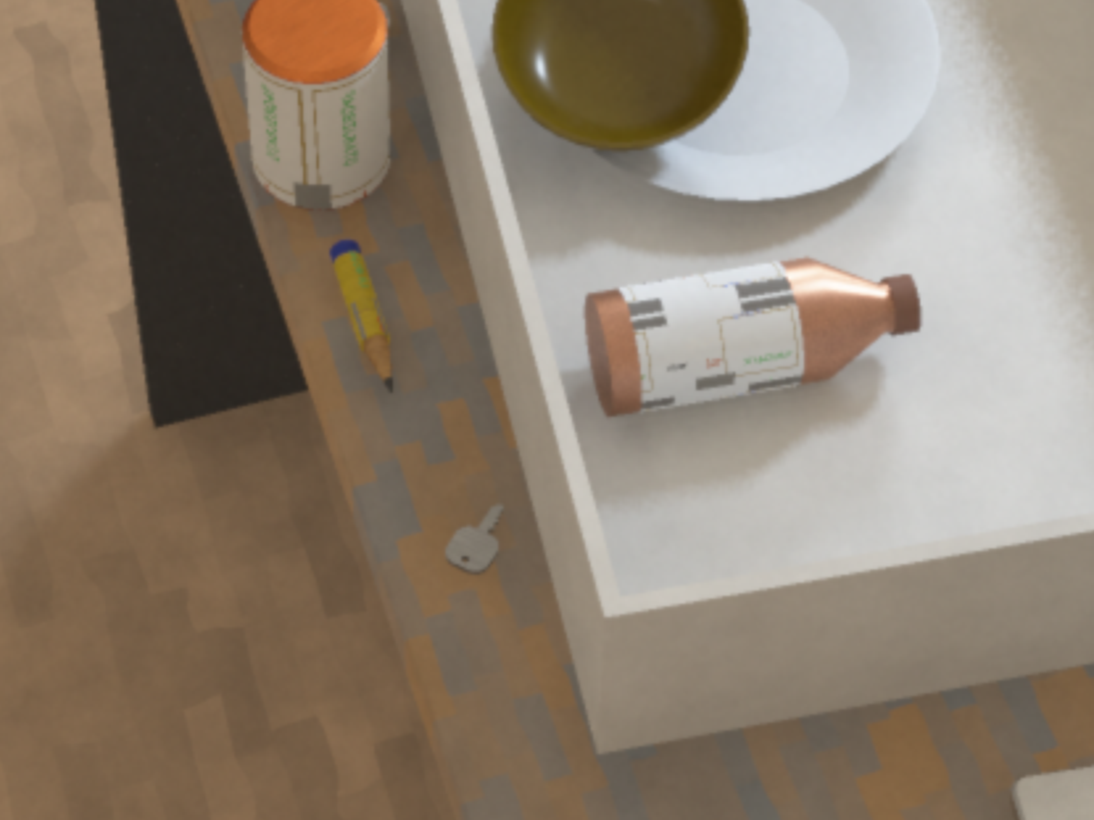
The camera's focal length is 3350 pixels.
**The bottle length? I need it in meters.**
about 0.17m

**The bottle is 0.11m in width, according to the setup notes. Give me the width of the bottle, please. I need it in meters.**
0.11m

